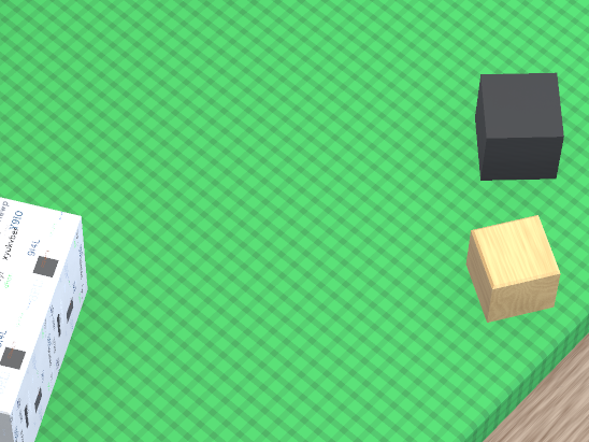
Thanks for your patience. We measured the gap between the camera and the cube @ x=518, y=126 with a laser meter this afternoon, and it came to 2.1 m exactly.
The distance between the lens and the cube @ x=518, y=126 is 2.1 m.
